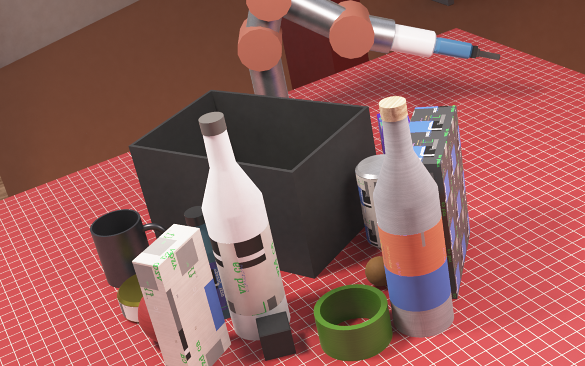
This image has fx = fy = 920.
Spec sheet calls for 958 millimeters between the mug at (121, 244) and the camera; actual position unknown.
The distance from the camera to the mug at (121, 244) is 1314 millimeters.
